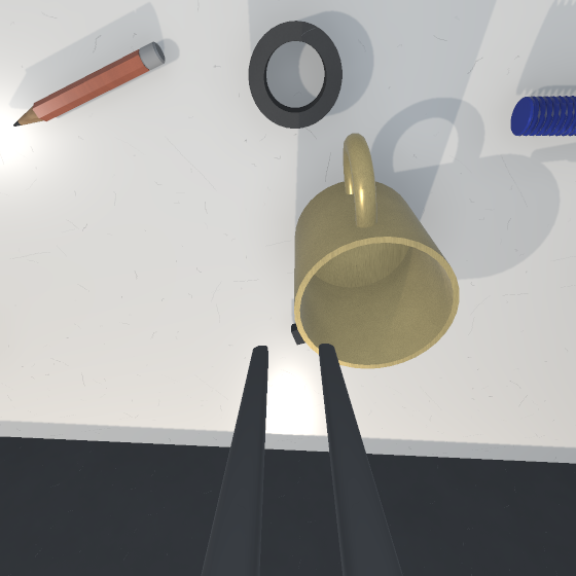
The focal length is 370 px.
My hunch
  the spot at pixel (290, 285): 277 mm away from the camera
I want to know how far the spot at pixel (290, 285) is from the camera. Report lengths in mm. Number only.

281

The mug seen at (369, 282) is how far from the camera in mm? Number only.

273

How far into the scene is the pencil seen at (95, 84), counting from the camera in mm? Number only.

201

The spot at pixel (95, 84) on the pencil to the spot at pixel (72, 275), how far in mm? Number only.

140

